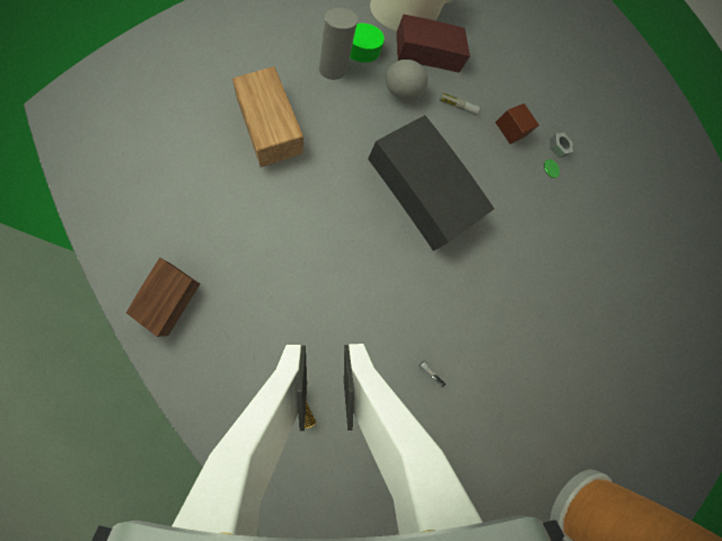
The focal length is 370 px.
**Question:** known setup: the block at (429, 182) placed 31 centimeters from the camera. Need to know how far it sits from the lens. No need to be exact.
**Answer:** 31 centimeters

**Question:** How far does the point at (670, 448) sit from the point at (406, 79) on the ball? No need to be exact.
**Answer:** 61 centimeters

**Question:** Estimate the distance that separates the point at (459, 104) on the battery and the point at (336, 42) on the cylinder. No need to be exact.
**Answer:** 15 centimeters

